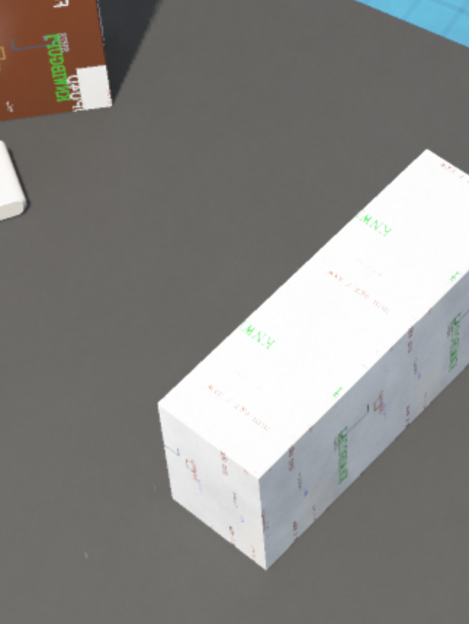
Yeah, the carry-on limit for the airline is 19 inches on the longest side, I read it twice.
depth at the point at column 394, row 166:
43.9 inches
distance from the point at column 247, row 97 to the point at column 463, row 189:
7.7 inches
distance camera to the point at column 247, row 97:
45.2 inches
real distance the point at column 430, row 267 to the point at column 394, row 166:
6.2 inches
